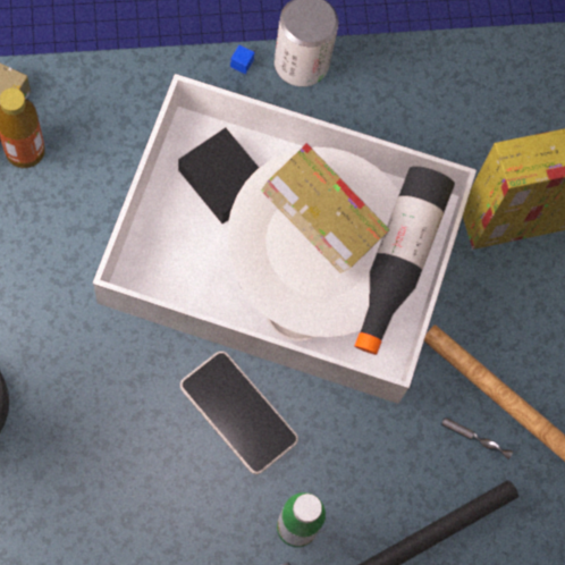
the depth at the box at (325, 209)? Approximately 1.52 meters.
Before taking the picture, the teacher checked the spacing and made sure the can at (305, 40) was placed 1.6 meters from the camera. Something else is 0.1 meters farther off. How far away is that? That would be 1.7 meters.
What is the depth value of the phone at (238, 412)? 1.53 meters.
